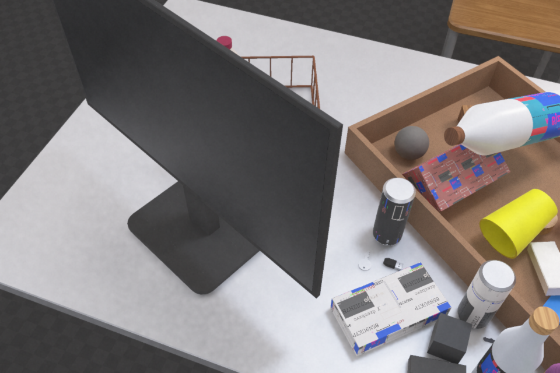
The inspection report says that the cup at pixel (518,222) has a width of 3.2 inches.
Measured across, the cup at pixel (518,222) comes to 3.2 inches.
